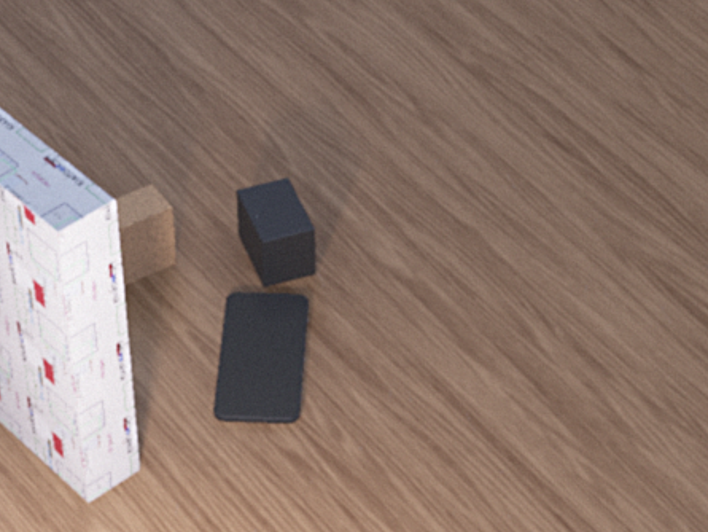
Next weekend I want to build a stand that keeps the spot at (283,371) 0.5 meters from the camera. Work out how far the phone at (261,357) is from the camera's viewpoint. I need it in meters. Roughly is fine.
2.2
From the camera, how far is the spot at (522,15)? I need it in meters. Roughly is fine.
2.6
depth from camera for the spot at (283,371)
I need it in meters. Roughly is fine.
2.2
